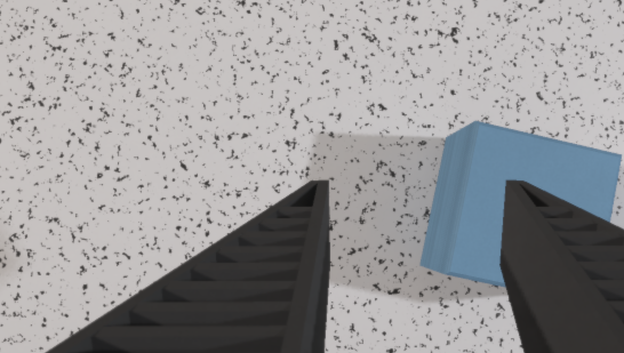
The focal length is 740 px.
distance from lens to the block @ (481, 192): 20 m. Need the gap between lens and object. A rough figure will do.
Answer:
I think there's been a mix-up: it looks like 20 cm, not 20 m.
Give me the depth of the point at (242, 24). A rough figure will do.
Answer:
I'd say 25 cm.
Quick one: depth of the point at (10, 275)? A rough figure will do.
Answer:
Estimated at 24 cm.
